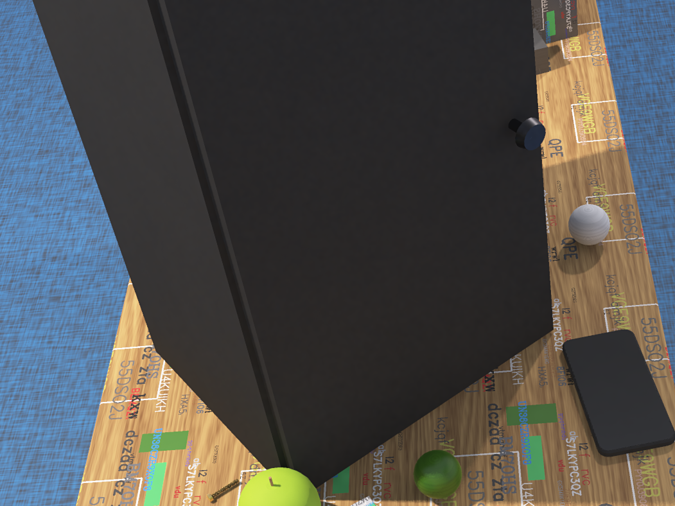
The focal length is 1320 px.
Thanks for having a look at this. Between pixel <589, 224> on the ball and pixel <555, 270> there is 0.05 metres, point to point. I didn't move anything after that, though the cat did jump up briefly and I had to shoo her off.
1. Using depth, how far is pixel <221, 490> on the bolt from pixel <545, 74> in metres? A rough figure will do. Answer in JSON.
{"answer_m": 0.61}
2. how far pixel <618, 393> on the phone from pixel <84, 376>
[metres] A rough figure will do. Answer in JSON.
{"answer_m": 1.25}
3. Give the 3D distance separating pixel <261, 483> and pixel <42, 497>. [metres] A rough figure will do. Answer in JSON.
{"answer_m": 1.07}
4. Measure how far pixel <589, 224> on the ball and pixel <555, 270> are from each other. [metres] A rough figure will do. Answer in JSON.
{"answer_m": 0.05}
